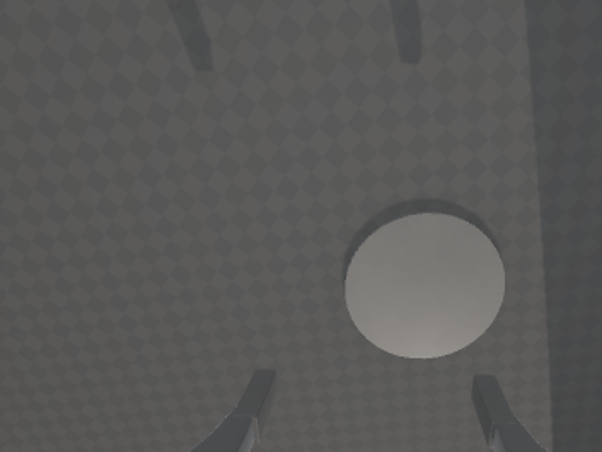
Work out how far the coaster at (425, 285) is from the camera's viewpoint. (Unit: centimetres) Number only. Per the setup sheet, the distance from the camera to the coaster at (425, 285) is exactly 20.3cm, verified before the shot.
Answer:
20.3
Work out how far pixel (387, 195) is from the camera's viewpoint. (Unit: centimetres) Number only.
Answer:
19.8
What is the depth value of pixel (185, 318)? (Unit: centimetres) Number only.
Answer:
23.9
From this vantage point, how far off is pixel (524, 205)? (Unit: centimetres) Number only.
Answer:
18.6
